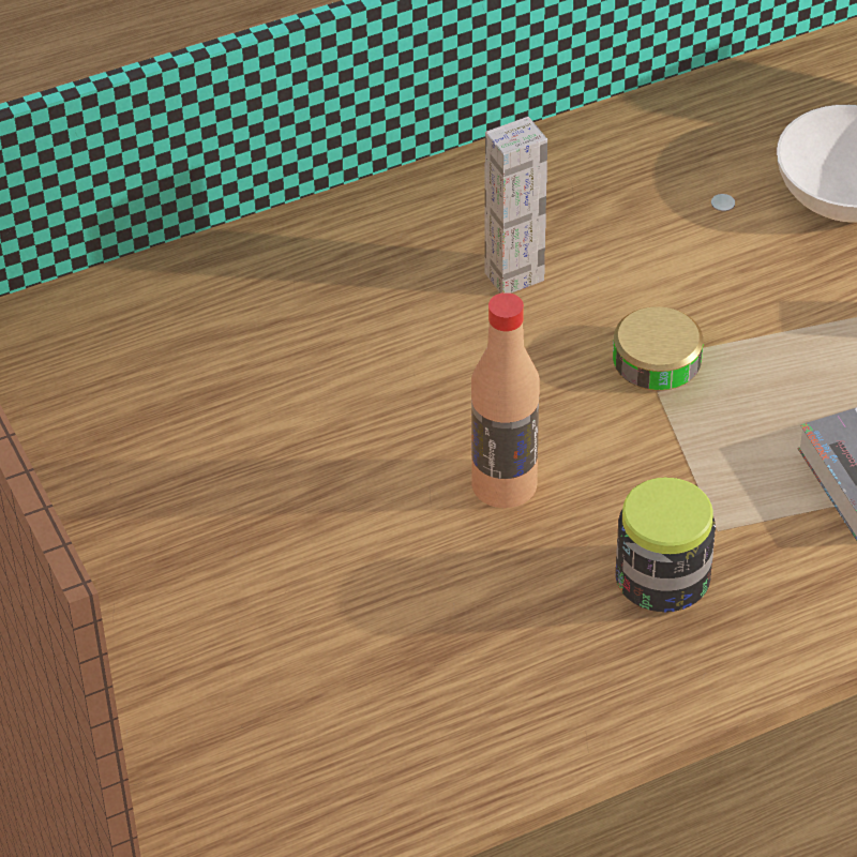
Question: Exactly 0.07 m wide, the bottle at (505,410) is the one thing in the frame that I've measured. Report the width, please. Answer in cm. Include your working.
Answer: Real span ≈ 7.0 cm (as stated)
Answer: 7.0 cm
